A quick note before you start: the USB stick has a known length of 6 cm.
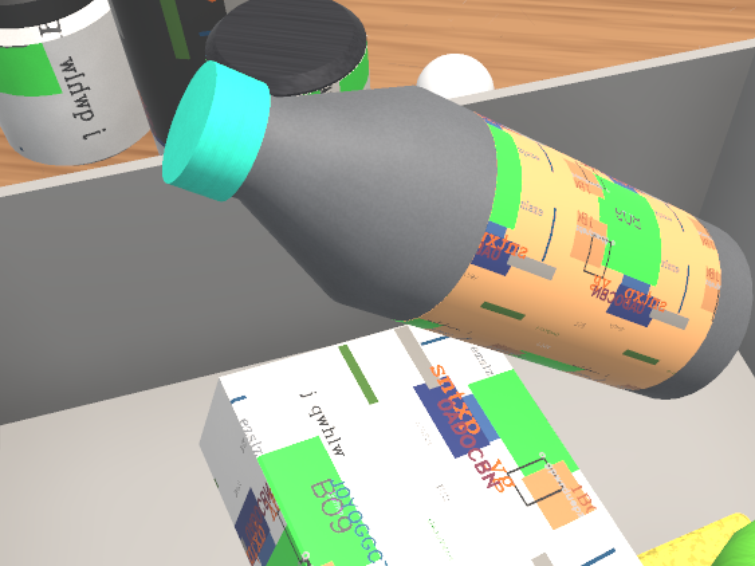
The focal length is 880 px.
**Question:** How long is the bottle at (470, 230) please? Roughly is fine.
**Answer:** Around 17 cm, longest side.

